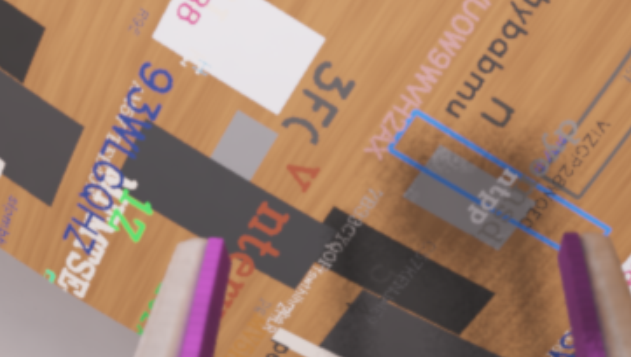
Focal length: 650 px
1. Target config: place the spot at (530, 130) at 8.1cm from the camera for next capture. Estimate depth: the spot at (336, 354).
33cm
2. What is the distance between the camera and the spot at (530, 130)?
26.9cm
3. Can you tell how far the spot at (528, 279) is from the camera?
30.1cm
